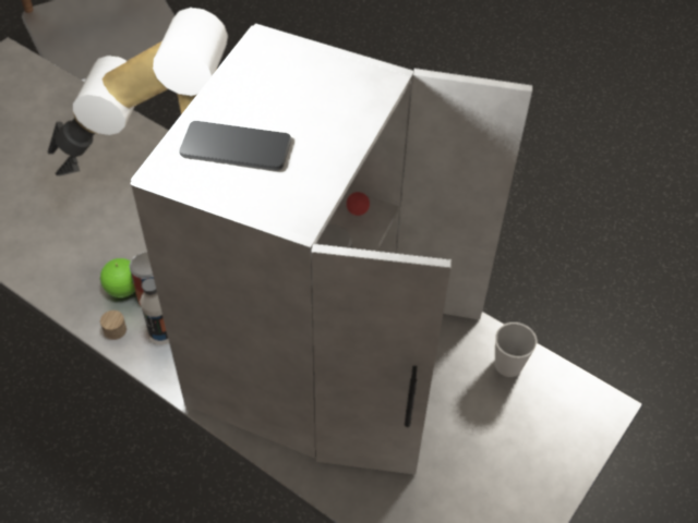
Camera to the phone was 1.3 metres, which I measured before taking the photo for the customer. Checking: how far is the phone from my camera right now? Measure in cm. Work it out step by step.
Distance from the camera ≈ 130.0 cm (given)
No estimate is needed, so the answer is 130.0 cm.
